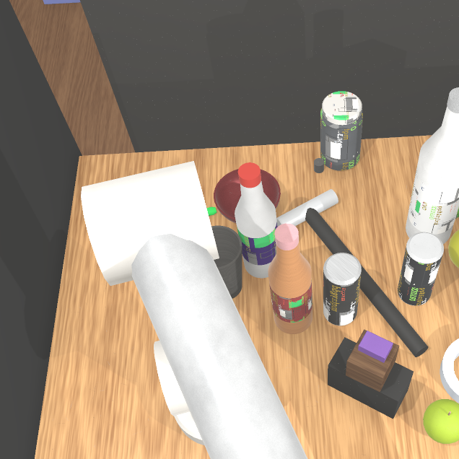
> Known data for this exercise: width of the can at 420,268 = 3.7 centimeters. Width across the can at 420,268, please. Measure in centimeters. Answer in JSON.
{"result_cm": 3.7}
